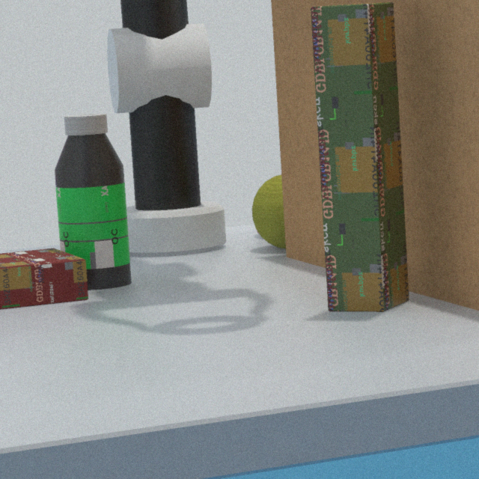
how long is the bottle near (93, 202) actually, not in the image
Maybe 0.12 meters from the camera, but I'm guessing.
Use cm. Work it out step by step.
Depth ≈ 144.0 cm
Edge pixels: (85, 114), (97, 288)
Size in the image = √((97 − 85)² + (288 − 114)²) = 174 px
Focal length ≈ 2050 px
Real size = depth × size in the image / focal length = 144.0 × 174 / 2050 = 12.2 cm
